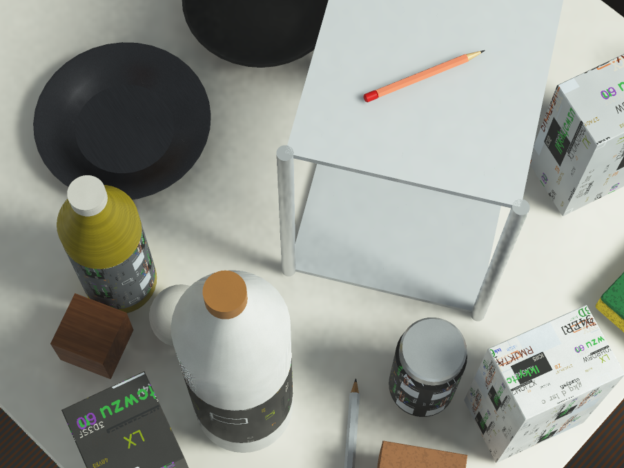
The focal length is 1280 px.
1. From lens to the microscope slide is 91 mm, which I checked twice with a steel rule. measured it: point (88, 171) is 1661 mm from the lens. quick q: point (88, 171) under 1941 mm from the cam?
yes
